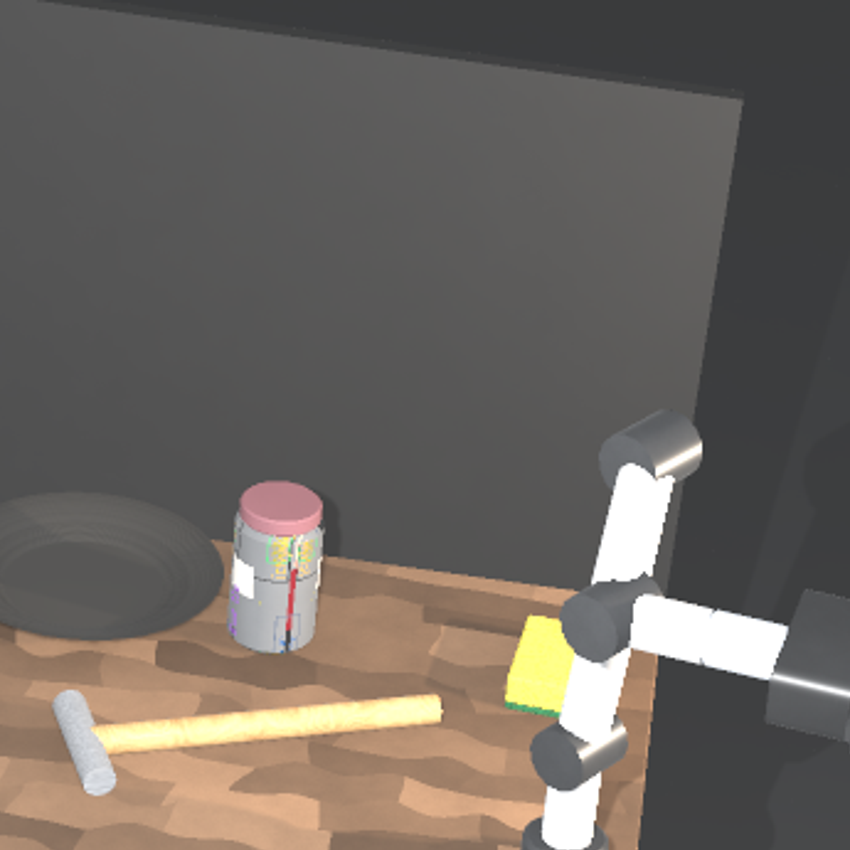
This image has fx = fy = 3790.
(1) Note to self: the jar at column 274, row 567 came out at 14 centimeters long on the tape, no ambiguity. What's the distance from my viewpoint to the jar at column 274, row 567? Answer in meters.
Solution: ~3.02 meters.
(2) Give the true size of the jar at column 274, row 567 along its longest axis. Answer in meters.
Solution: 0.14 meters.
